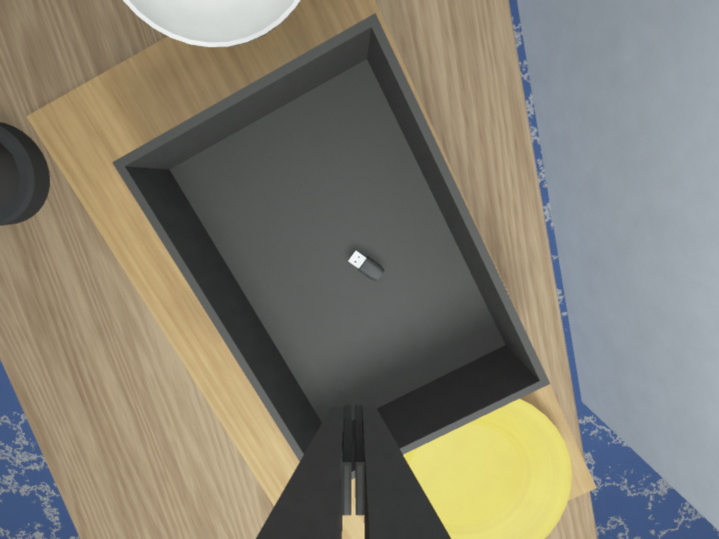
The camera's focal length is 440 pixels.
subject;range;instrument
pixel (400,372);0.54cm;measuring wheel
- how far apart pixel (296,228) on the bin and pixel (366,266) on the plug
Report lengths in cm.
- 7cm
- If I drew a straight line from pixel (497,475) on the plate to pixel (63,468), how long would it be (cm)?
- 44cm
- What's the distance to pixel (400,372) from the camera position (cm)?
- It looks closer to 43cm, so I'd double-check that 0.54cm.
